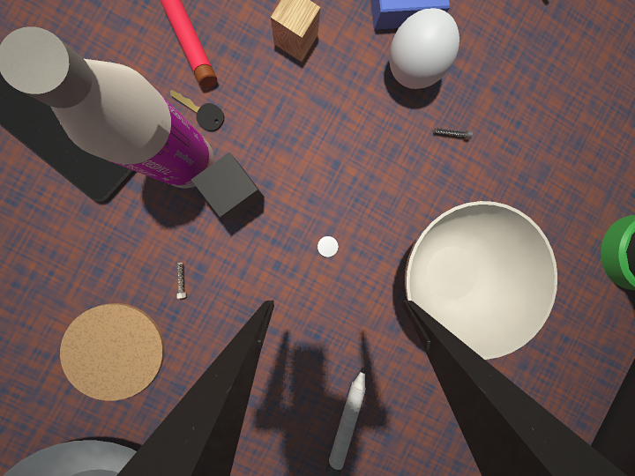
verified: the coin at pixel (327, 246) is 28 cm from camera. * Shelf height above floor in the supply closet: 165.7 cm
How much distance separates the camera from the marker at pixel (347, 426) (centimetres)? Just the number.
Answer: 27.1
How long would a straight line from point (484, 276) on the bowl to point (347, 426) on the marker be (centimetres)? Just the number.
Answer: 22.4
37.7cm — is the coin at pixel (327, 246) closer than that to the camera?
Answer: yep
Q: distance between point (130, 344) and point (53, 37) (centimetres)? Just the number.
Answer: 26.1
